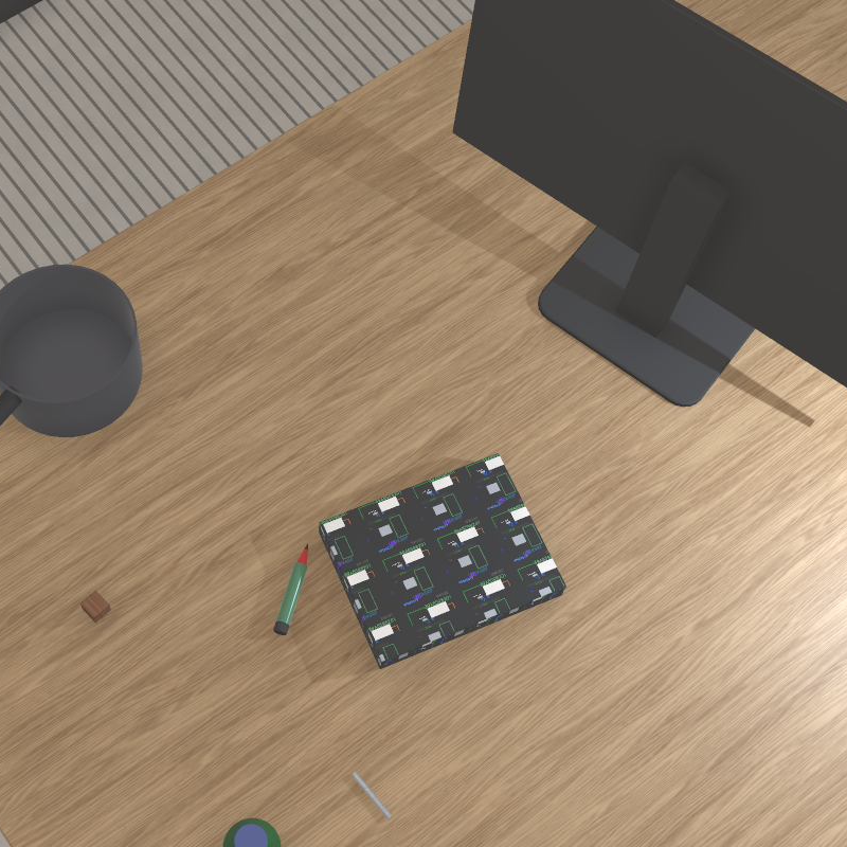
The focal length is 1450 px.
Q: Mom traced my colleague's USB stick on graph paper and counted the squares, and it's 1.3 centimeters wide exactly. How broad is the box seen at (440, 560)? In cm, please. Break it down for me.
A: Depth ≈ 153.4 cm
Endpoints: (347, 596), (532, 521)
Apparent span = √((532 − 347)² + (596 − 521)²) = 200 px
True span = depth × apparent span ÷ focal length = 153.4 × 200 ÷ 1450 = 21.2 cm
